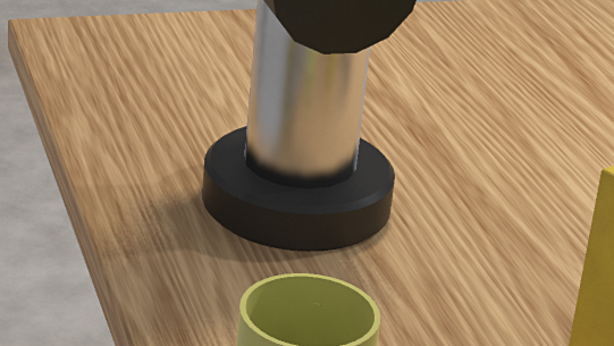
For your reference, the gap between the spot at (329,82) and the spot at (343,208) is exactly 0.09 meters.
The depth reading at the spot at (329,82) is 1.14 meters.
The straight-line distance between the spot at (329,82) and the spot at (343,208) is 0.09 meters.
